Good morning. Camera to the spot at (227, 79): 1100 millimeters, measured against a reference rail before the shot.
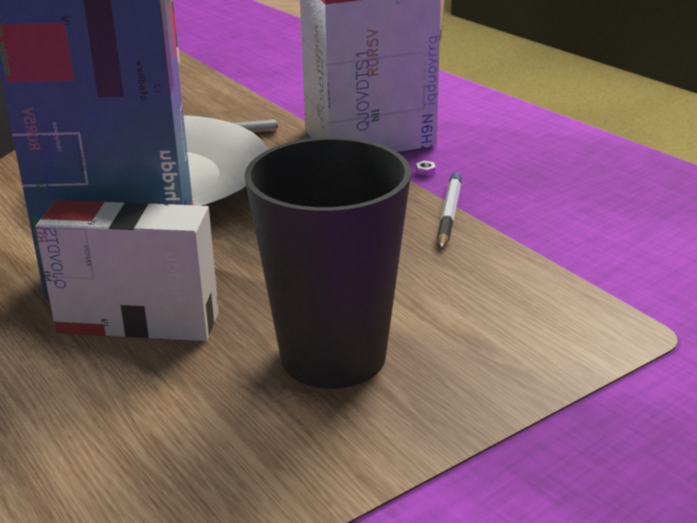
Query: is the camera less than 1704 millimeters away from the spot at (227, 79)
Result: yes
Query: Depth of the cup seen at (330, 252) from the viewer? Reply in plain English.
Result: Measured from the camera, the cup seen at (330, 252) is 581 millimeters away.
